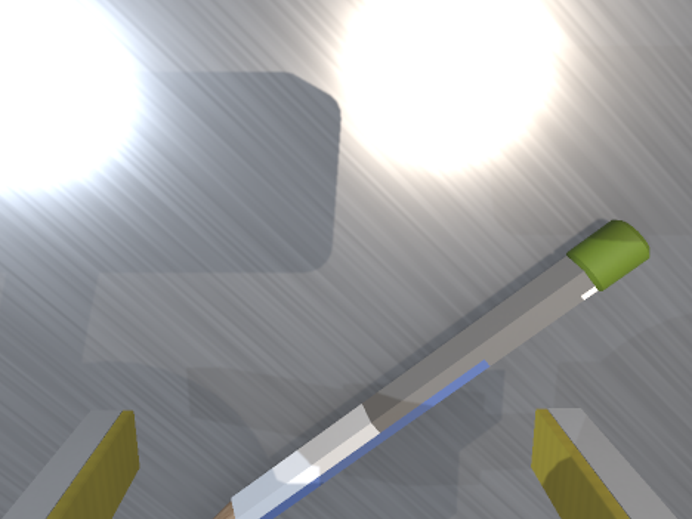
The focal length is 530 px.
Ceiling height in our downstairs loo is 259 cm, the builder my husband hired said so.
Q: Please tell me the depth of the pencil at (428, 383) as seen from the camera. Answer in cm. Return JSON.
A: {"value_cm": 11.2}
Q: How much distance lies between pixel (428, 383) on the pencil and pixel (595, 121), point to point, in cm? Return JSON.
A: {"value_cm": 6.3}
